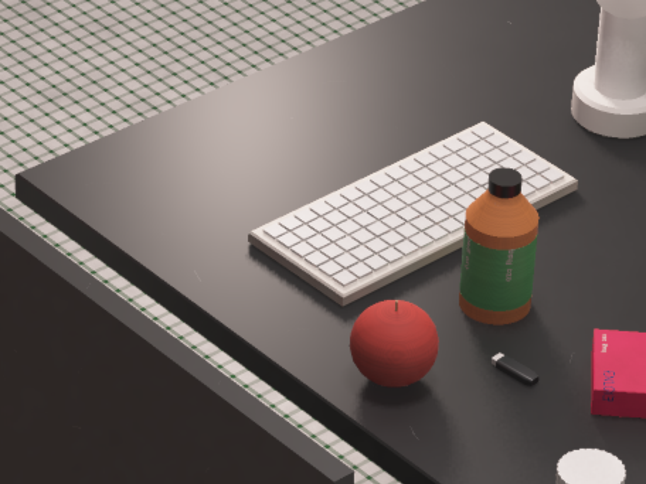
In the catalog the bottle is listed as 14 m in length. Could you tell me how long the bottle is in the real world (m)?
14 m can't be right. It looks like about 0.15 m.
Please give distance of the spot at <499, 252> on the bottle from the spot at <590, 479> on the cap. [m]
0.26 m
